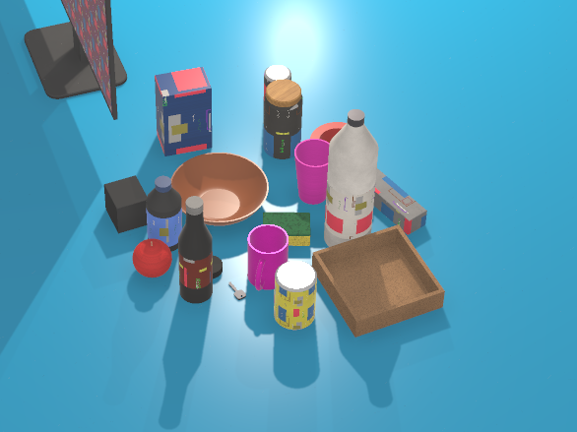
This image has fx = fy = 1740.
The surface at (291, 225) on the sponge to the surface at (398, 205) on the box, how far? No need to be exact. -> Around 0.2 metres.
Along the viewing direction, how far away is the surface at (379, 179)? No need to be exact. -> Depth: 3.3 metres.
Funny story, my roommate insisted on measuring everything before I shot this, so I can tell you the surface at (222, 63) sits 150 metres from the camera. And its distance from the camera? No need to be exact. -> I think there's been a mix-up: it looks like 3.6 metres, not 150 metres.
